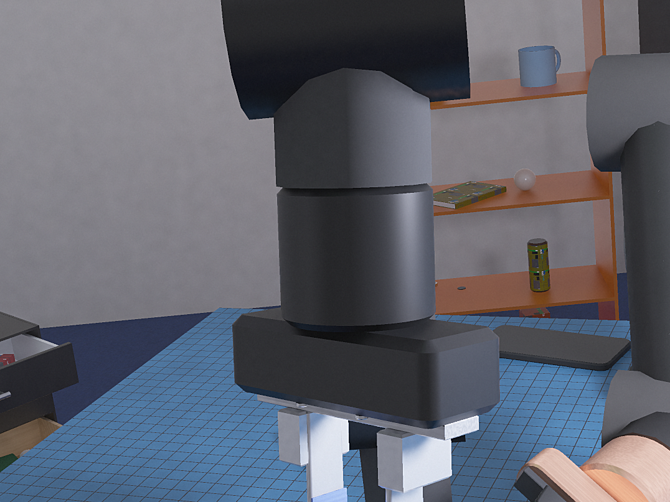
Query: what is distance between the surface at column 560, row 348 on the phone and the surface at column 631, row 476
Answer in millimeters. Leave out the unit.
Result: 551
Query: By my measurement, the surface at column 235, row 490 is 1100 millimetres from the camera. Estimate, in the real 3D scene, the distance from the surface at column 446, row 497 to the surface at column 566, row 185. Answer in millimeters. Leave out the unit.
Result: 2378
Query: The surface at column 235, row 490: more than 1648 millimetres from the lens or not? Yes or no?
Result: No
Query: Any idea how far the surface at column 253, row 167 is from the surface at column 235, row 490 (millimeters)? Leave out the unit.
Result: 2977
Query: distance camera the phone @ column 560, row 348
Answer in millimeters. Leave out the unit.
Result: 1311
